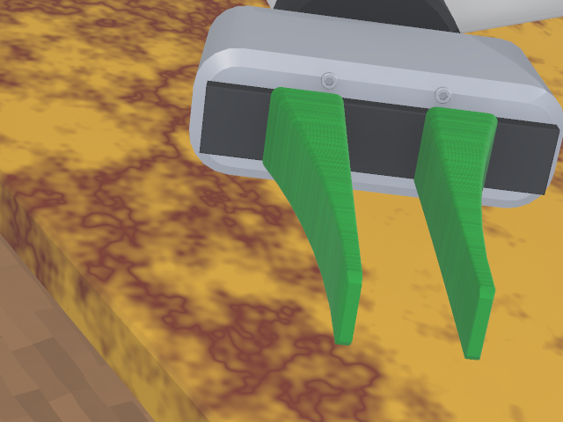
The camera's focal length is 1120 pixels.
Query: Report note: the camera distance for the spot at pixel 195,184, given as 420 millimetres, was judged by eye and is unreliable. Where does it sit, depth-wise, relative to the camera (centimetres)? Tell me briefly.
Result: About 53.8 centimeters.
